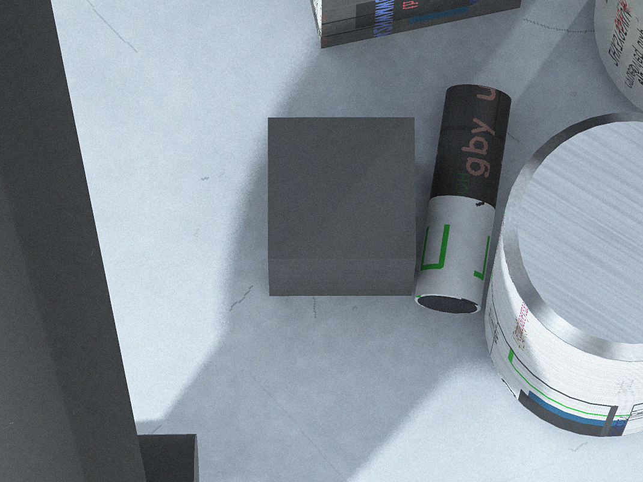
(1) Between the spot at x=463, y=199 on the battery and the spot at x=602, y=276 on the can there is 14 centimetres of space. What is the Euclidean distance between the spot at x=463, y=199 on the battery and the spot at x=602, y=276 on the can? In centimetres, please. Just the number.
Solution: 14
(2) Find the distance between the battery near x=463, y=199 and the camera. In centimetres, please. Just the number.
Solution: 138.8
